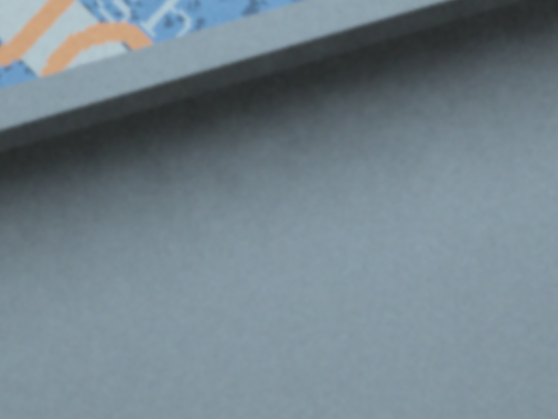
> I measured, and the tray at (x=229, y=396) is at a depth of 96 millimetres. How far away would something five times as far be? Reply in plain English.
That comes to 480 millimetres.
